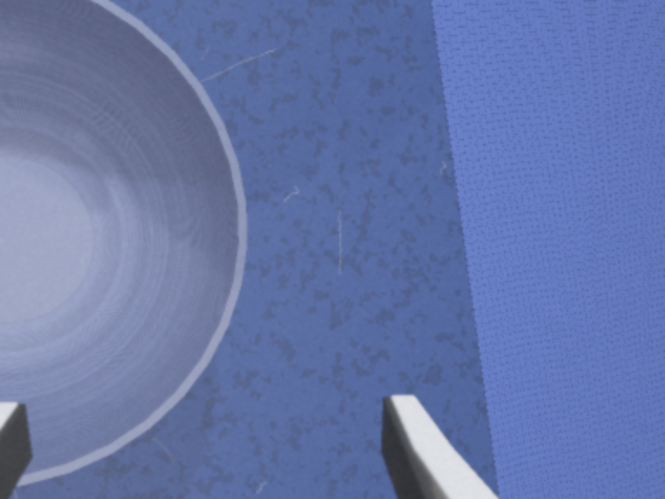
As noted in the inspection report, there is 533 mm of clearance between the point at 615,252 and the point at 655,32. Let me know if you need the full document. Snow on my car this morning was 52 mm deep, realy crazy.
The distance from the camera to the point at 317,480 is 397 mm.
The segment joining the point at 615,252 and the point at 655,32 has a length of 533 mm.
